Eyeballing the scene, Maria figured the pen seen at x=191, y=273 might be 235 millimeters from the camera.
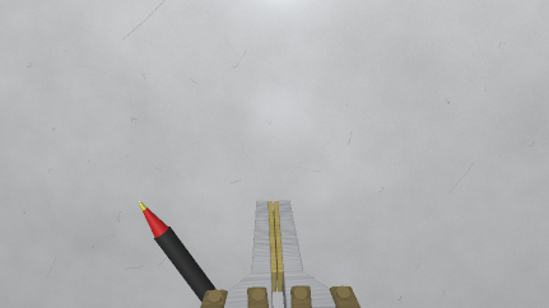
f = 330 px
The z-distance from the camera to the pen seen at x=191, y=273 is 171 millimeters.
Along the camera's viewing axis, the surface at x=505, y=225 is 162 millimeters out.
